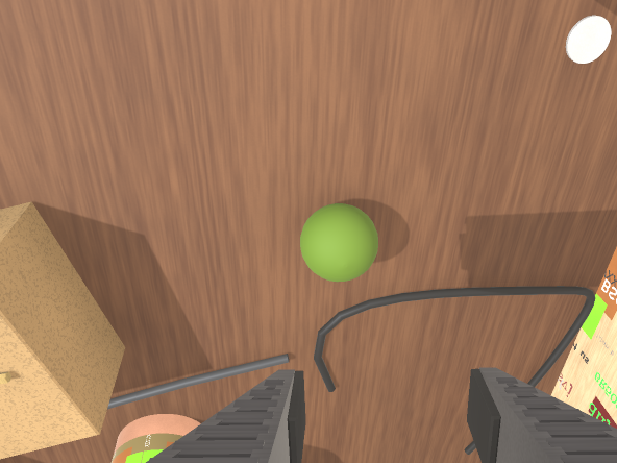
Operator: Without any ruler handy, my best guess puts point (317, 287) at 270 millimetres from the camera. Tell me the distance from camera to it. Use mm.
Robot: The depth is 287 millimetres.
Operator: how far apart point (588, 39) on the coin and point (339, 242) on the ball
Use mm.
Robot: Looks like 150 millimetres.
